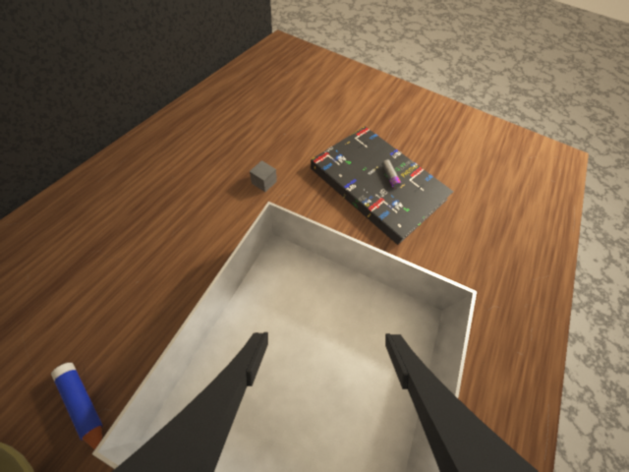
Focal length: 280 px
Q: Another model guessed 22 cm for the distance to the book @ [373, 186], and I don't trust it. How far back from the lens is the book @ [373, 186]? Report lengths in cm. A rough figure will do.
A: 46 cm.
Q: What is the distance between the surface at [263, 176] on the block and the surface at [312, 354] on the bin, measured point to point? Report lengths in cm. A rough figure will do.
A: 27 cm.
